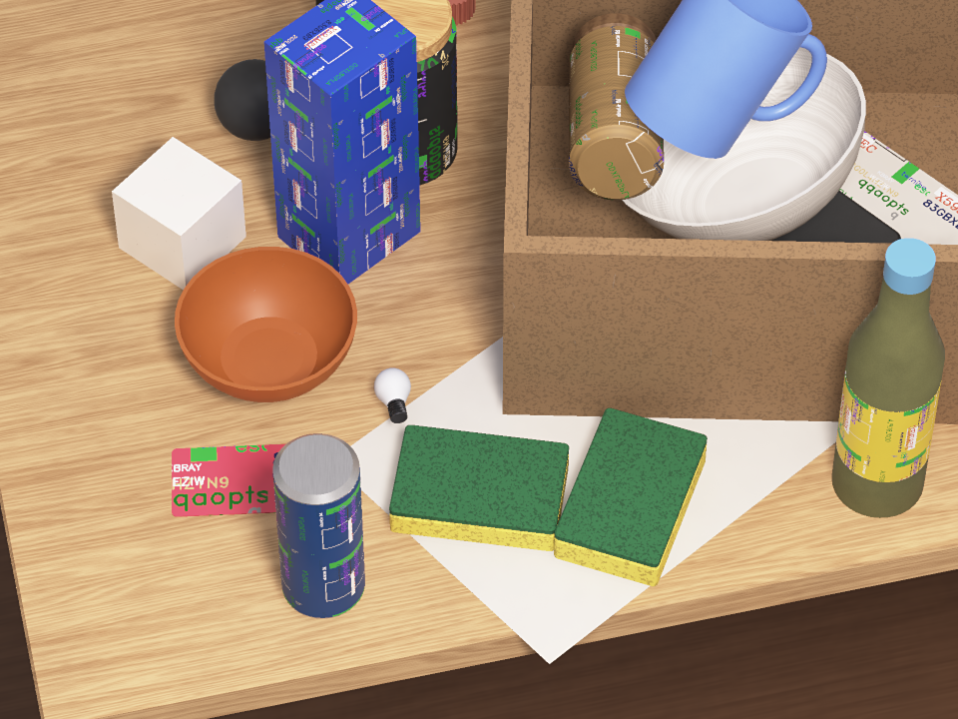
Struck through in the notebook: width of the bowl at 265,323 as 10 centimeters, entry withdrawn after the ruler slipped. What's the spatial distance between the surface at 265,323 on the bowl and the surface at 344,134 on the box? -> 16 centimeters.
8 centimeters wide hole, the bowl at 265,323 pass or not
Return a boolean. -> False
